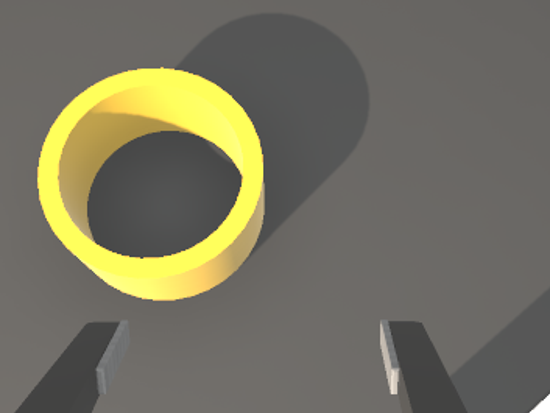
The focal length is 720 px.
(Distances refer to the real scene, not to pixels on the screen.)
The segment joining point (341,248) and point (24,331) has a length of 15 cm.
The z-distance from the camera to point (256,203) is 29 cm.
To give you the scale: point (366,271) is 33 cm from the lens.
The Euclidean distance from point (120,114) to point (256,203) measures 8 cm.
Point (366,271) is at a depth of 33 cm.
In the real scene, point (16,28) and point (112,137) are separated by 9 cm, point to point.
